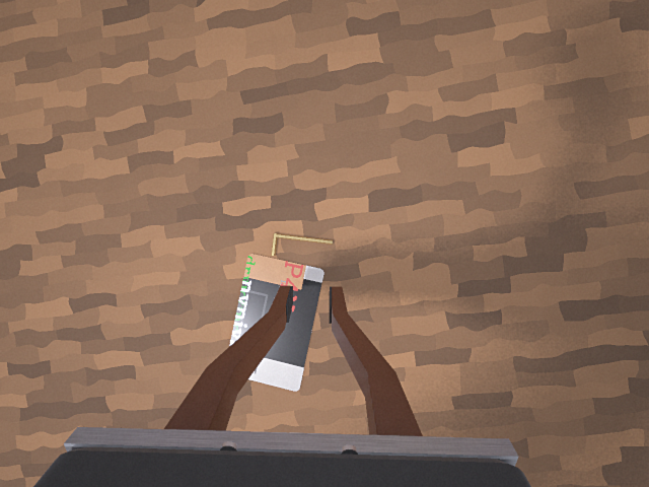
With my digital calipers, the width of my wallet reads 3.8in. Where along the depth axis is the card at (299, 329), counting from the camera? 8.1in.
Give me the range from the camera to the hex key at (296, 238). 8.1in.
